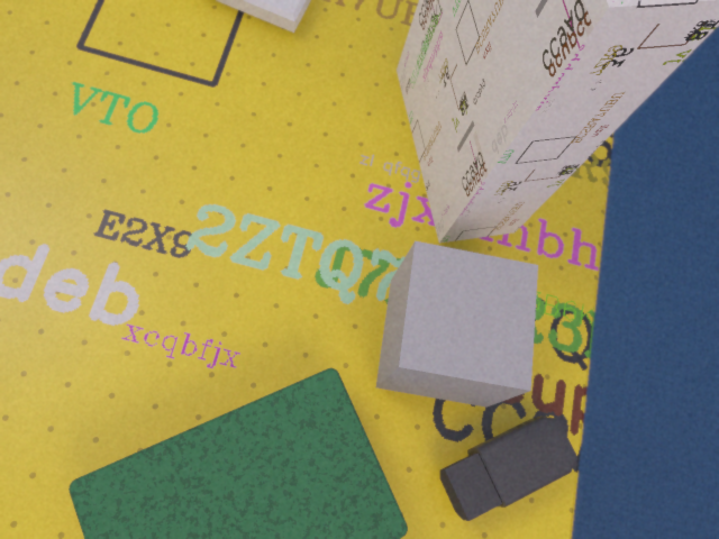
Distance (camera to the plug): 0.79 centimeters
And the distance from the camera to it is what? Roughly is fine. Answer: 0.79 centimeters can't be right. It looks like about 26 centimeters.
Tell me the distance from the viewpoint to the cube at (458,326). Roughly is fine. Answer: 24 centimeters.
